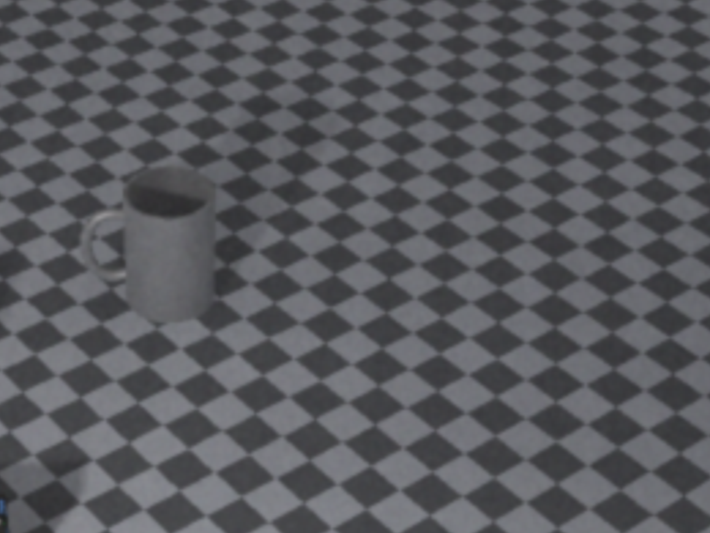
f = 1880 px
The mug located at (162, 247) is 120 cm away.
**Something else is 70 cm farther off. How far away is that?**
190 cm

